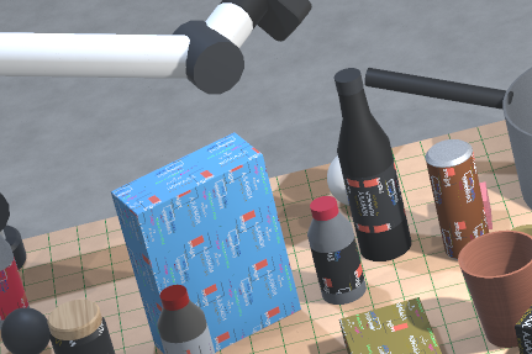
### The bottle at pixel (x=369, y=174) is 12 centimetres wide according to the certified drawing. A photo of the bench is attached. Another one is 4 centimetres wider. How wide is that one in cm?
That comes to 16 centimetres.

